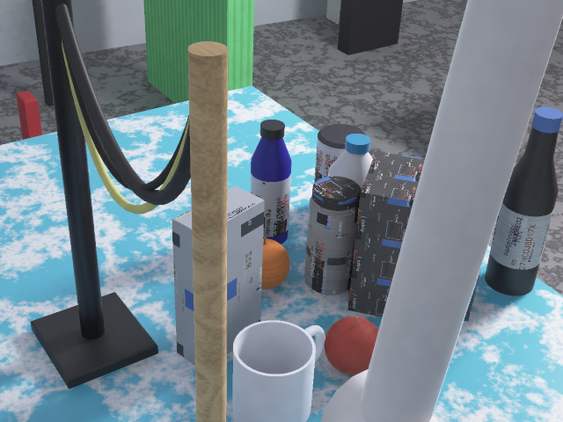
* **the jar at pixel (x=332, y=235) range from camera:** 93cm
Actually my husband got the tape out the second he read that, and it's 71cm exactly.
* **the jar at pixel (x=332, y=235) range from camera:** 71cm
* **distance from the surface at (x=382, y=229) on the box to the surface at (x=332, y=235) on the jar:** 5cm
